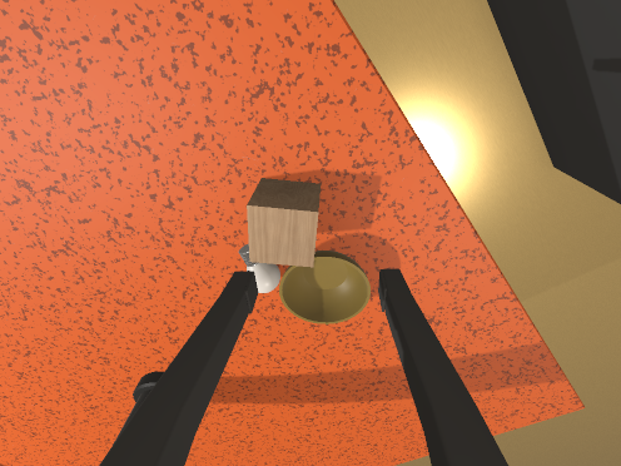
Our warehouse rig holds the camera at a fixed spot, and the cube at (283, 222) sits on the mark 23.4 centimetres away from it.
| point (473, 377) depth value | 41.8 centimetres |
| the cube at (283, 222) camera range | 23.4 centimetres |
